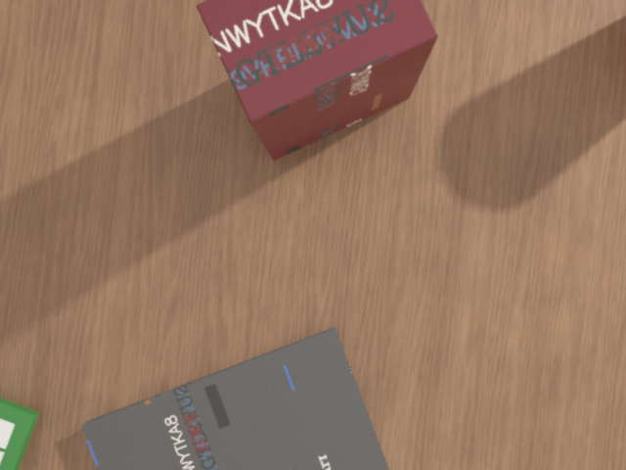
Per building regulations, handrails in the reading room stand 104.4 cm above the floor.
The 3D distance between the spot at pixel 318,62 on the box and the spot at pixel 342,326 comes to 22.5 cm.
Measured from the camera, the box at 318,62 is 45.8 cm away.
